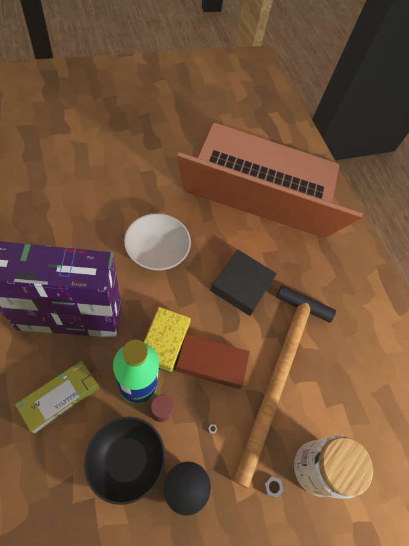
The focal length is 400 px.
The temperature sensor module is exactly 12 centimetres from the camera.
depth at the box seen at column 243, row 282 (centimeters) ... 74
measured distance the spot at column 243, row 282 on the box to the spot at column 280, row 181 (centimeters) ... 28
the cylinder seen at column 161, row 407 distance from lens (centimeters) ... 60
